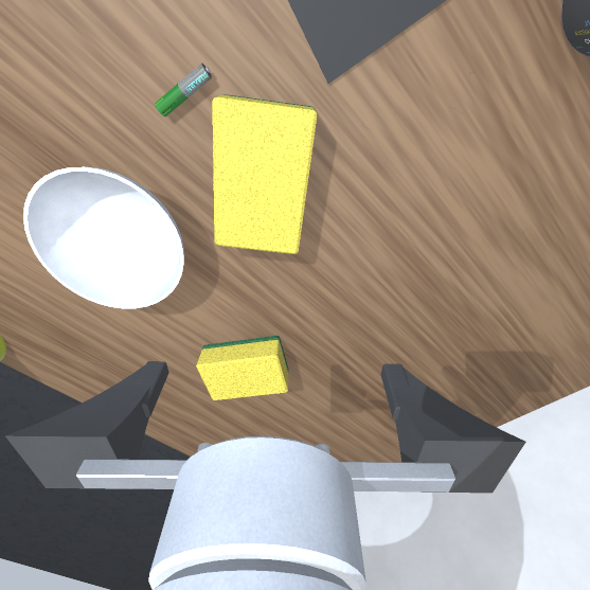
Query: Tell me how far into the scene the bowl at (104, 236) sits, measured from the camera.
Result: 29.9 centimetres.
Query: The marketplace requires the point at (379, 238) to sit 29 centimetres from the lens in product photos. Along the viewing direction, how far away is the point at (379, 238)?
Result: Close to 29.9 centimetres.
